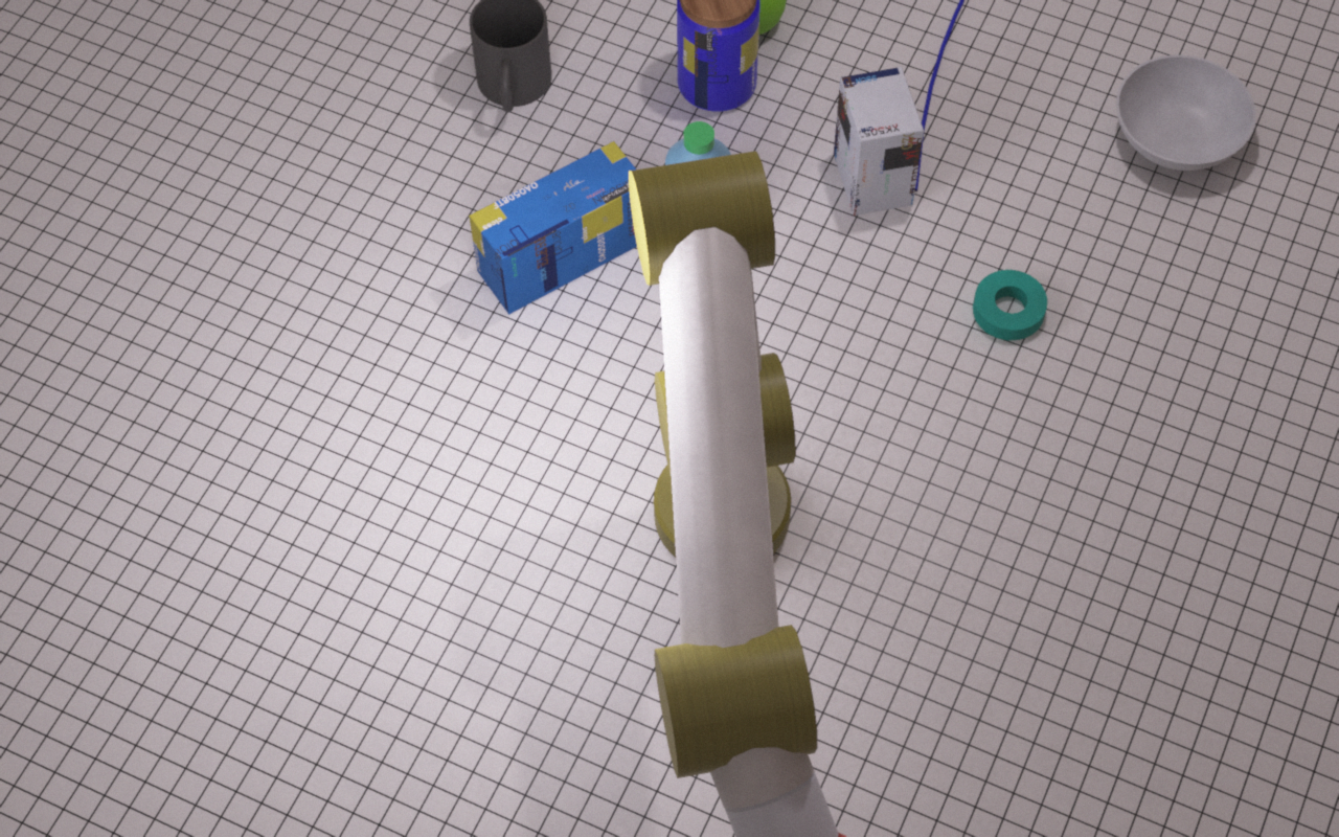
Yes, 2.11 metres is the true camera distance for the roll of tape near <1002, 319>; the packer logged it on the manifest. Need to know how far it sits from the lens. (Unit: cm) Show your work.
Depth ≈ 211.0 cm (your figure)
So the depth is 211.0 cm.
